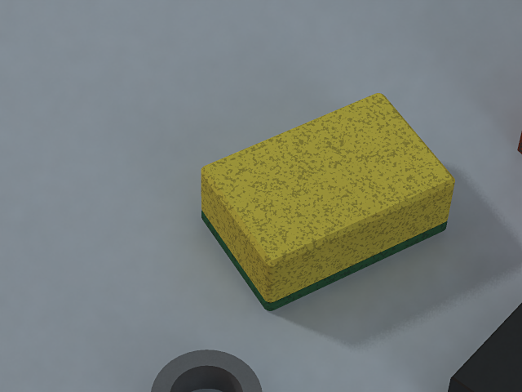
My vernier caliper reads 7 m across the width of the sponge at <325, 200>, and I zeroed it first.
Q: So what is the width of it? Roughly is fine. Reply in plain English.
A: It looks closer to 7 cm, so I'd double-check that 7 m.
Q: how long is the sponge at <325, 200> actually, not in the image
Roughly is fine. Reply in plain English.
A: It's about 11 cm long.
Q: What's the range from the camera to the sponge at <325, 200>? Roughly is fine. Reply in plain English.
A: Roughly 69 cm.
